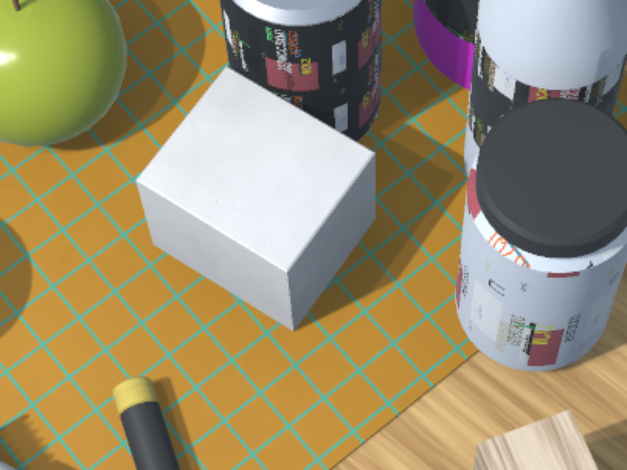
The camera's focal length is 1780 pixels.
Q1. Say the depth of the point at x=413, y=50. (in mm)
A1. 813

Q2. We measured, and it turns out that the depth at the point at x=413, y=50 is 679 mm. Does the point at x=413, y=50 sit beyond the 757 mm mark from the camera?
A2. no

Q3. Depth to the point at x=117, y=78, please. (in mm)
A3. 639

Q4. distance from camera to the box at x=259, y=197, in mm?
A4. 595

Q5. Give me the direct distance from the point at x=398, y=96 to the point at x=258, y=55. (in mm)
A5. 91

